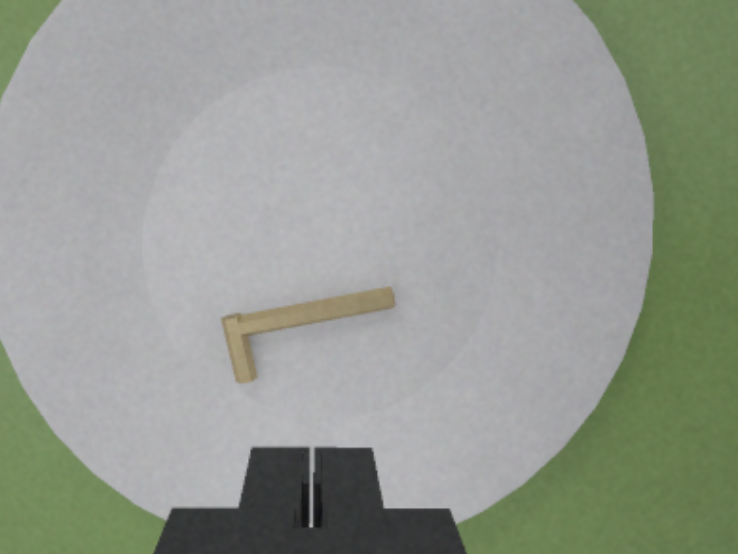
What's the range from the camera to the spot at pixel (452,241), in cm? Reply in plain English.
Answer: Maybe 25.8 cm.
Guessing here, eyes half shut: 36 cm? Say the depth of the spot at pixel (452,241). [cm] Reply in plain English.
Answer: Depth: 25.8 cm.
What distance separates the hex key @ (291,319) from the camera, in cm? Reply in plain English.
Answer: I'd say 24.7 cm.
